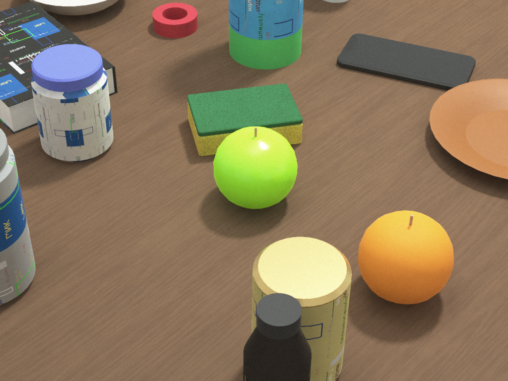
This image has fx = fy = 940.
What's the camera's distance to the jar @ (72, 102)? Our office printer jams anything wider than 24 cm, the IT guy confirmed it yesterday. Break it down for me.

Actual span: about 11.9 cm
Edges: (63, 45), (82, 161)
Span in pixels = sqrt((82 - 63)^2 + (161 - 45)^2) = 118 px
Distance = focal length * actual span / span in pixels = 940 * 11.9 / 118 = 94.8 cm
